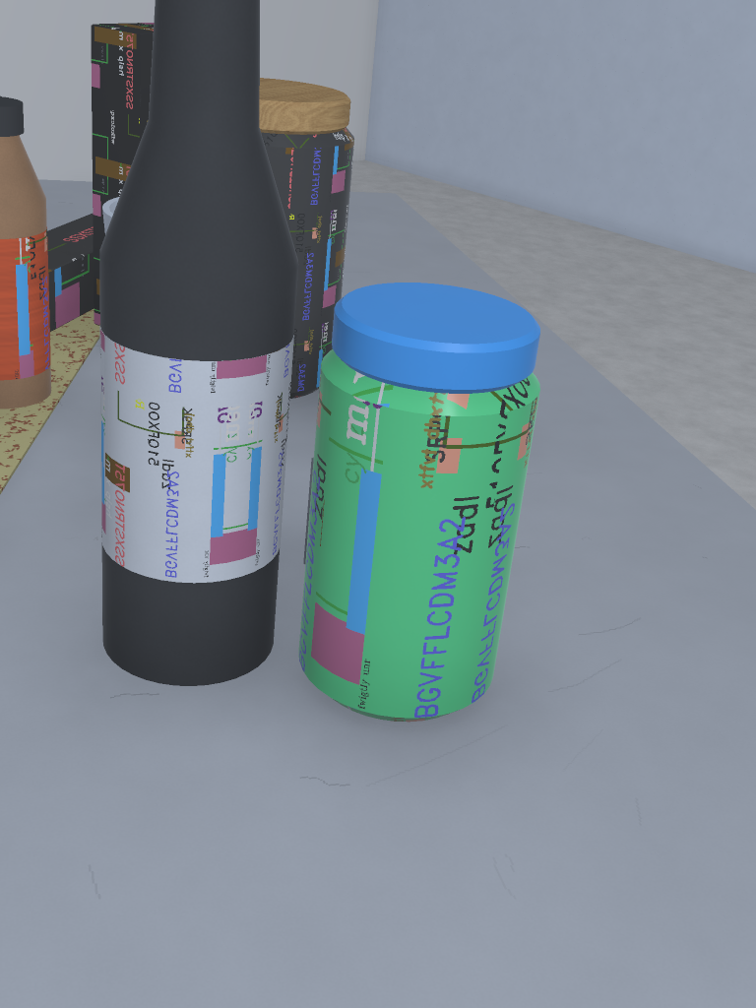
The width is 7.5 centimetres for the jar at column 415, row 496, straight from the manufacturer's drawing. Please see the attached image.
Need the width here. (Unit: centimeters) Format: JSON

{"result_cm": 7.5}

